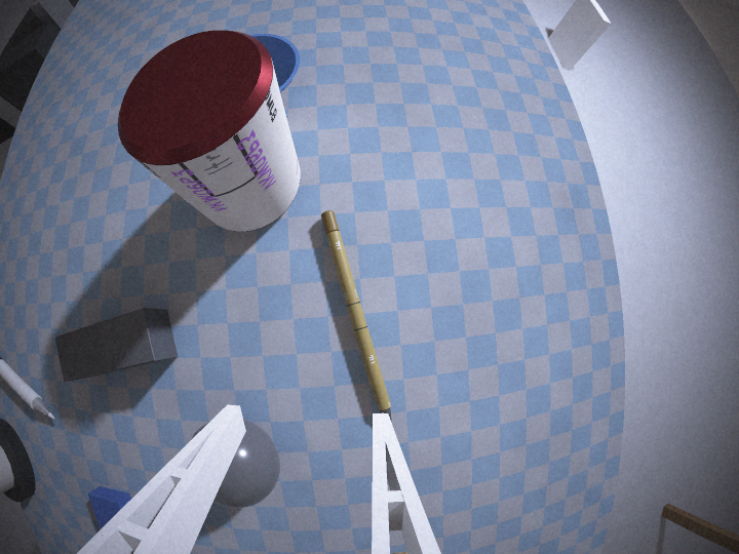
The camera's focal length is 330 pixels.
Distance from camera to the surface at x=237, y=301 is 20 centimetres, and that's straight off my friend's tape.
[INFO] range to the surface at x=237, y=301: 20 centimetres
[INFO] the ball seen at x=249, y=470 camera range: 14.1 centimetres
